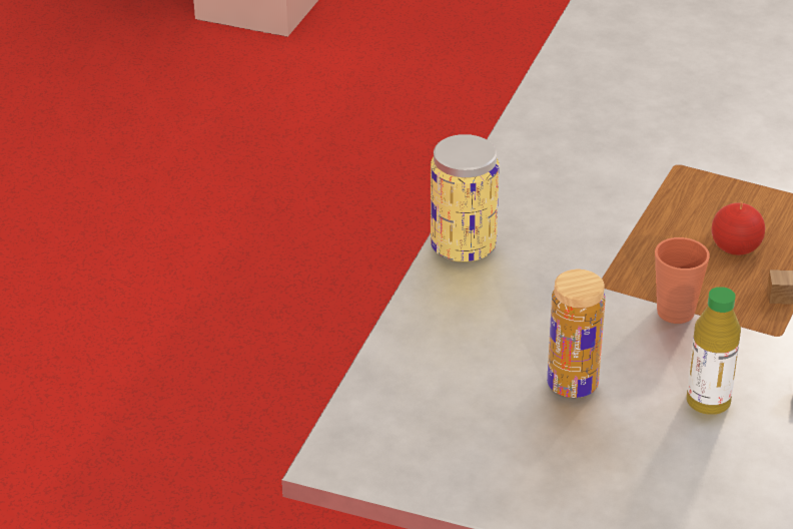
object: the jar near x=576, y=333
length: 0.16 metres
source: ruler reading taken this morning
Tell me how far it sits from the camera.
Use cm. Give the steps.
Actual size = 16.0 cm (as stated)
Edge pixels: (571, 397), (580, 269)
Apparent size = √((580 - 571)² + (397 - 269)²) = 128 px
Focal length ≈ 1790 px
Distance = focal length × actual size / apparent size = 1790 × 16.0 / 128 = 223.8 cm
